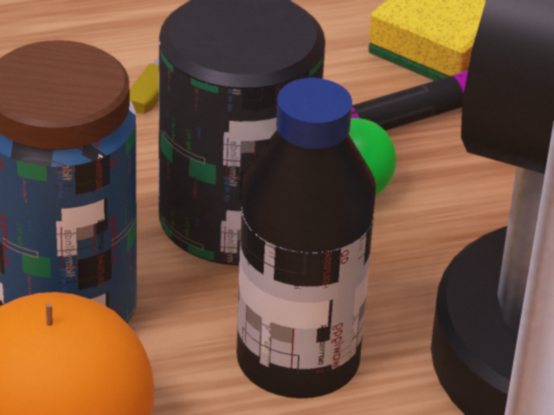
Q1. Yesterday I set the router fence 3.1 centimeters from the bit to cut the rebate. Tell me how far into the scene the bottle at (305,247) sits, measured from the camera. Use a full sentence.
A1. The depth at the bottle at (305,247) is 83.2 centimeters.

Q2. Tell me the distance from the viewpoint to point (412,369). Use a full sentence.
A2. Point (412,369) sits 90.4 centimeters from the camera.

